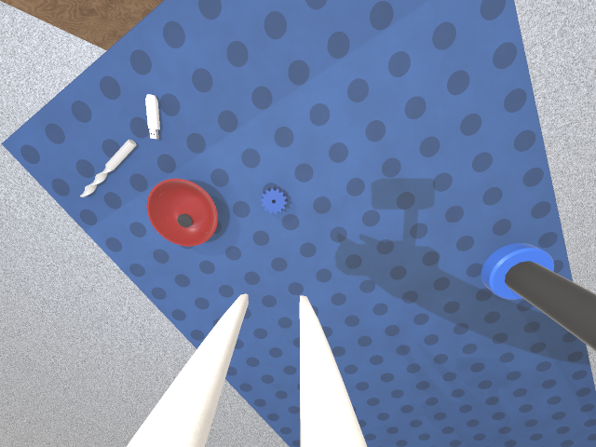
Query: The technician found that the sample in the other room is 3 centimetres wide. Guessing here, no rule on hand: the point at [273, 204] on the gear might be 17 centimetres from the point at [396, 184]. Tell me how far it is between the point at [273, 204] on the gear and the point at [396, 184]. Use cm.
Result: 17.4
